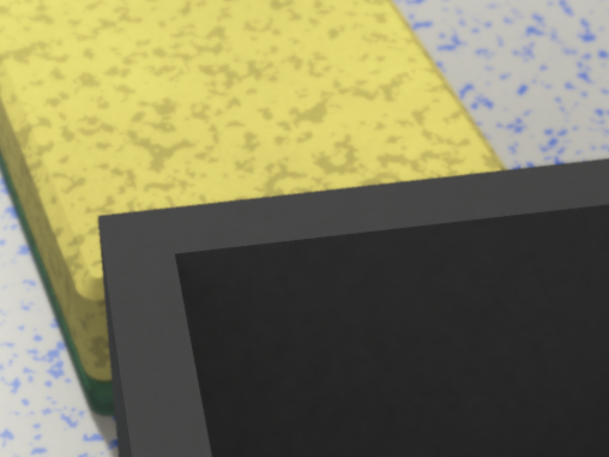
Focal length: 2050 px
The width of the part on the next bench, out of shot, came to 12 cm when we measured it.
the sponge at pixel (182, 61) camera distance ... 29.4 cm
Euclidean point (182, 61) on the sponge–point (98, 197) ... 3.1 cm
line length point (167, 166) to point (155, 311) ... 9.5 cm
